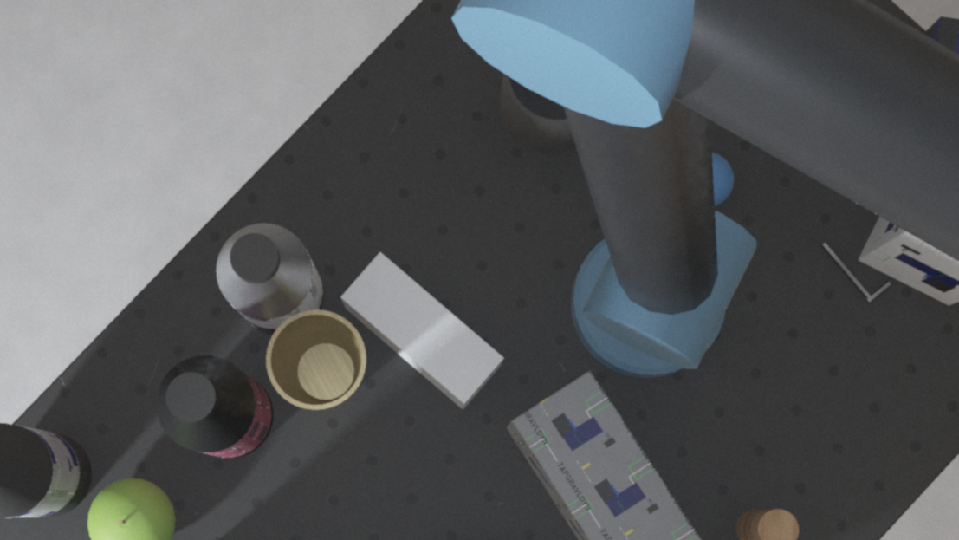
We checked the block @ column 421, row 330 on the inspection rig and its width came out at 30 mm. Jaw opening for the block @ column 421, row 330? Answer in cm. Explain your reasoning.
Physical size = 3.0 cm (from the question)
There's nothing to calculate: the width is 3.0 cm.
